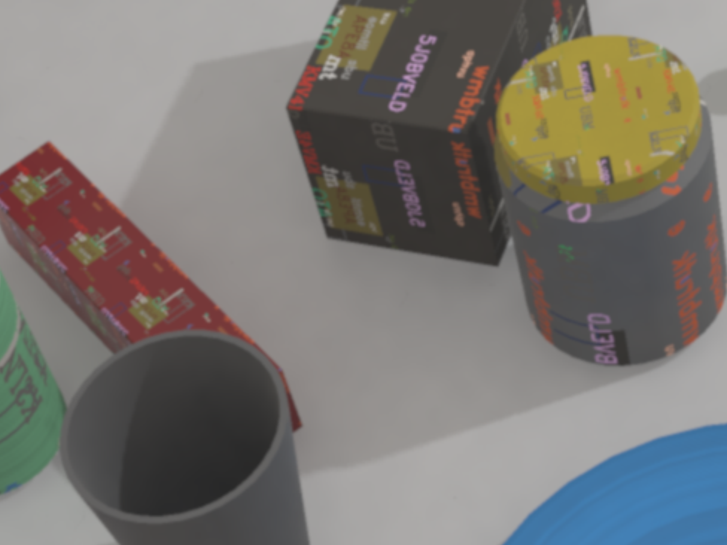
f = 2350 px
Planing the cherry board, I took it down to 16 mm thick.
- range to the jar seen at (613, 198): 932 mm.
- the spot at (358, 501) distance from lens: 1001 mm.
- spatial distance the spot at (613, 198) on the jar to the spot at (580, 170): 17 mm.
